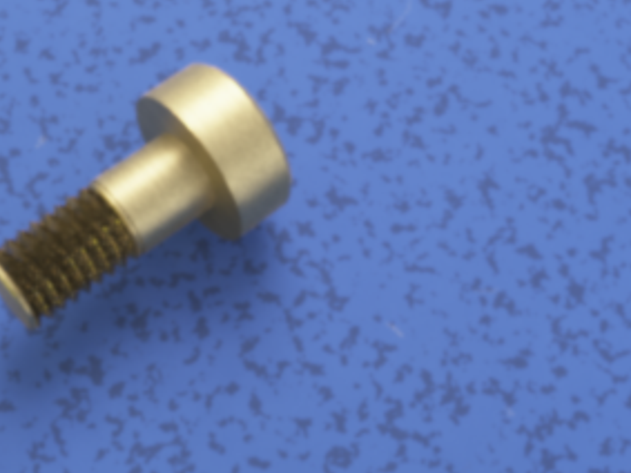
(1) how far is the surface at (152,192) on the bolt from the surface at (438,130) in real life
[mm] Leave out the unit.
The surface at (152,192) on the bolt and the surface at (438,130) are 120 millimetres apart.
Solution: 120
